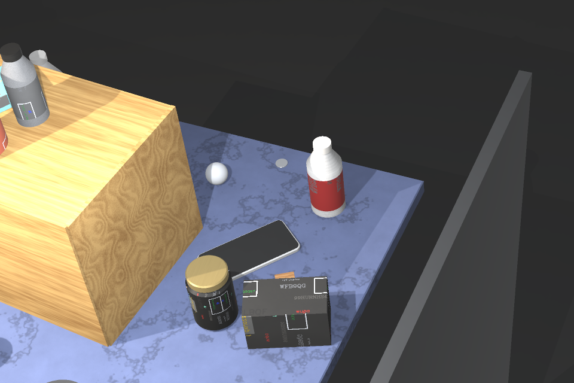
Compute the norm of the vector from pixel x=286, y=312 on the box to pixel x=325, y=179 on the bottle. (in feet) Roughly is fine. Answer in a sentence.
It comes to 1 foot.
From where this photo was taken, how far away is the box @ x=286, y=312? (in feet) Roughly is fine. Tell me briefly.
Approximately 5 feet.
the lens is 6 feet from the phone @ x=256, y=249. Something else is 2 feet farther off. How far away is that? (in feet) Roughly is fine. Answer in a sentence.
That would be 8 feet.
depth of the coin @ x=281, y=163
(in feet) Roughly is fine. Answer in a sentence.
The depth is 6 feet.
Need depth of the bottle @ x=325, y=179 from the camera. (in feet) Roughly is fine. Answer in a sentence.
The camera is 6 feet from the bottle @ x=325, y=179.
